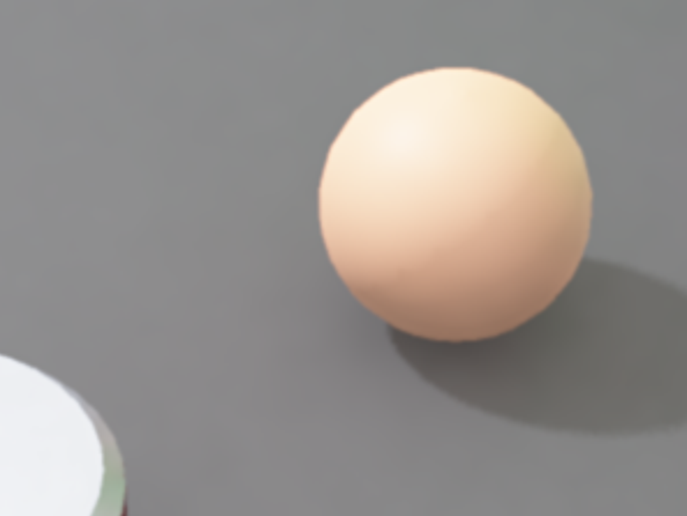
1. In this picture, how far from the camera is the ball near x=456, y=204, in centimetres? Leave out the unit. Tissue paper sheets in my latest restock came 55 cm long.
64.7
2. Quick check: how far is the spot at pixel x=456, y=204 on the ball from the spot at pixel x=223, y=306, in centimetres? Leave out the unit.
7
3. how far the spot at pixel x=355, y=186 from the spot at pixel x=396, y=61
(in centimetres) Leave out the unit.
11.6
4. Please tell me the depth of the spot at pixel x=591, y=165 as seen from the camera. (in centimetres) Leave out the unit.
73.5
